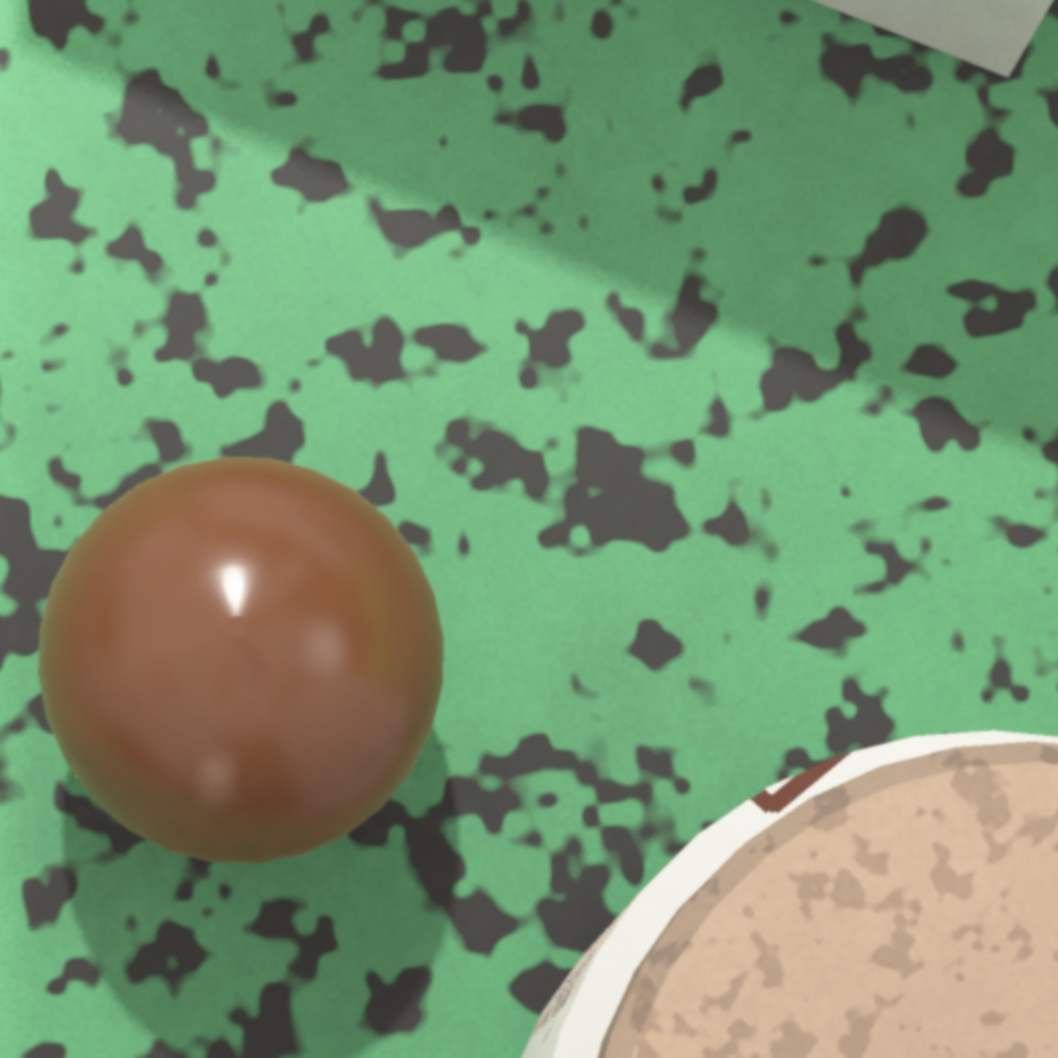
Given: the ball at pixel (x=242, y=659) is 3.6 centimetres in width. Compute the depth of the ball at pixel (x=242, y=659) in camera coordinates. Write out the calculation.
Physical span ≈ 3.6 cm, as given
Edges: (38, 660), (442, 660)
Apparent span = 442 - 38 = 404 px
Focal length ≈ 3730 px
Depth = focal length · physical span / apparent span = 3730 · 3.6 / 404 = 33.2 cm
